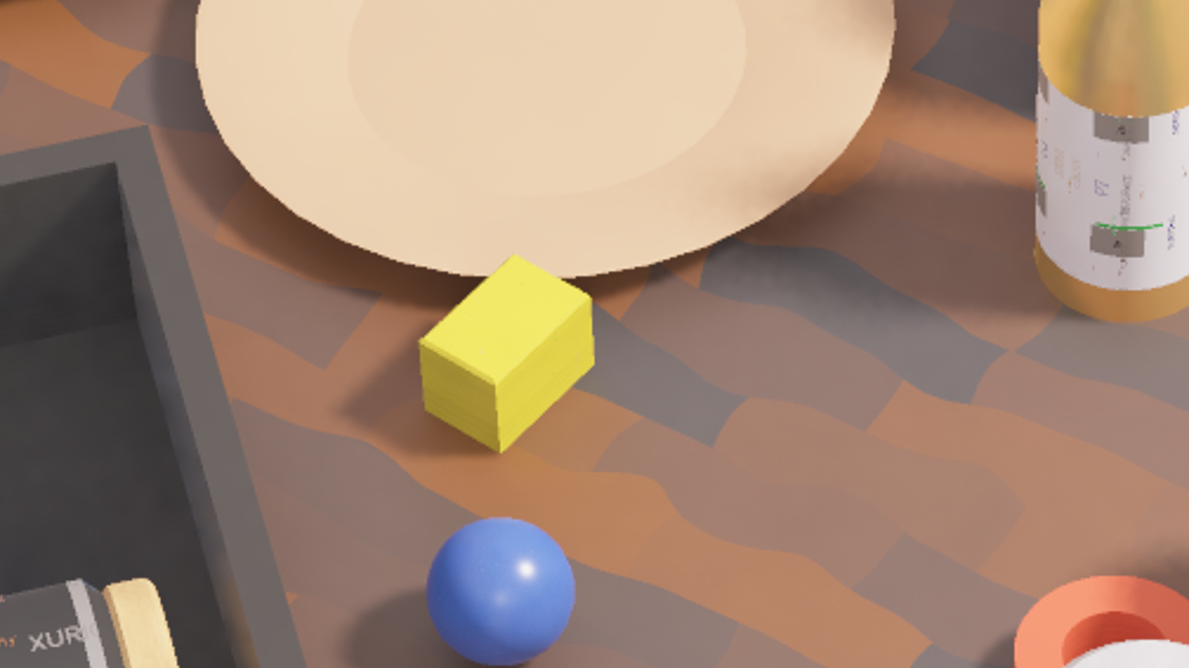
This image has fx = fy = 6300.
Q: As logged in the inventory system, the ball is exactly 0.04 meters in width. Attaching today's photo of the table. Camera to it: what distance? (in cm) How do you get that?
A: Actual size = 4.0 cm (from the question)
Endpoints: (428, 591), (574, 591)
Size in pixels = 574 - 428 = 146 px
Depth = focal length * actual size / size in pixels = 6300 * 4.0 / 146 = 172.6 cm
